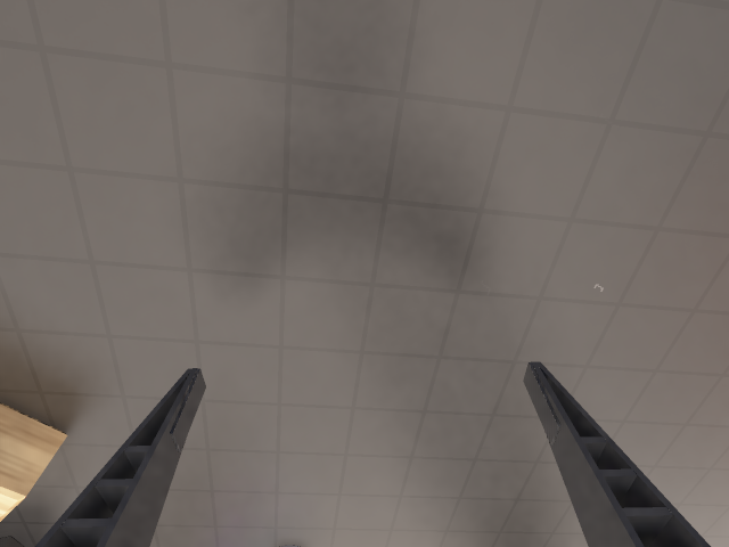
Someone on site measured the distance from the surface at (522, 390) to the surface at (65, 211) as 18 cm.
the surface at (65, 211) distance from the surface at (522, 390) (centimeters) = 18
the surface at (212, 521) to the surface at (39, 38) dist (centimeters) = 21.7
